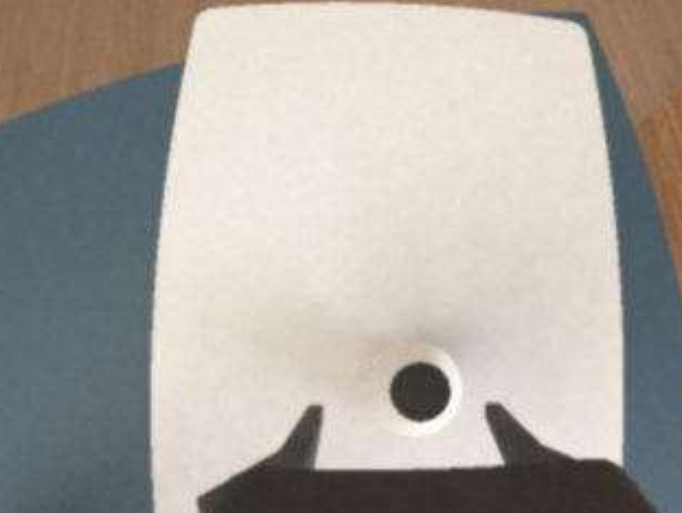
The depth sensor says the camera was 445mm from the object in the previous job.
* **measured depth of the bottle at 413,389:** 237mm
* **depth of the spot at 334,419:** 351mm
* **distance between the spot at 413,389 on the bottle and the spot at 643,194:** 293mm
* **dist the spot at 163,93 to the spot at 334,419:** 312mm
